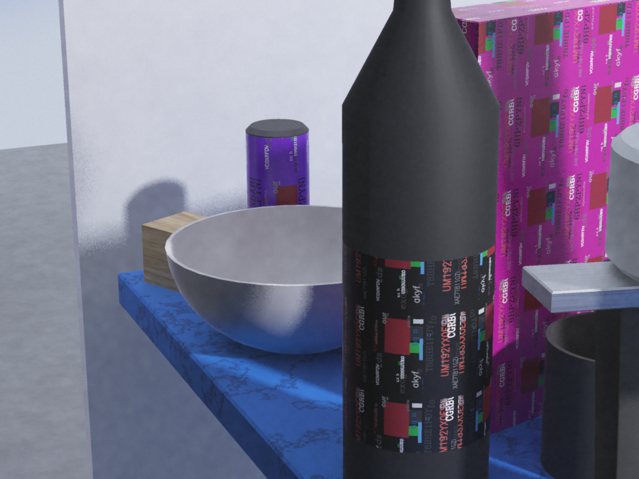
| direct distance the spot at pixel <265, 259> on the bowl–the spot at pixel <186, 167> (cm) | 21.8 |
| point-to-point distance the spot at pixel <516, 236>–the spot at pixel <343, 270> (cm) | 13.6 |
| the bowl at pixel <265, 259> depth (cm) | 115.9 |
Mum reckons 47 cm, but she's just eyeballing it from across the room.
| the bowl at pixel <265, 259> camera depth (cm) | 115.9 |
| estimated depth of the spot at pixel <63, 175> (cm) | 496 |
